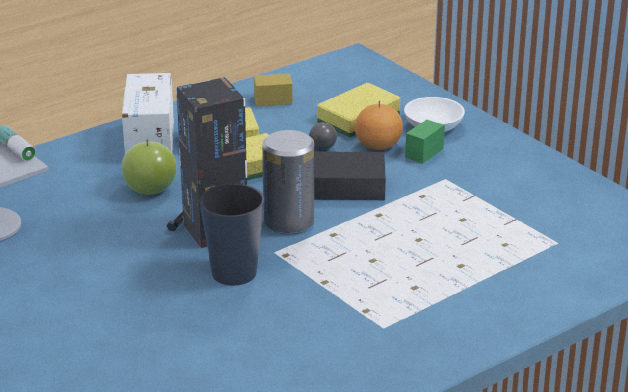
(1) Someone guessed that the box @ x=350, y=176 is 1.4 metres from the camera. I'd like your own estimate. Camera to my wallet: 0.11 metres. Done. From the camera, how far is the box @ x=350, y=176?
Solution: 1.96 metres
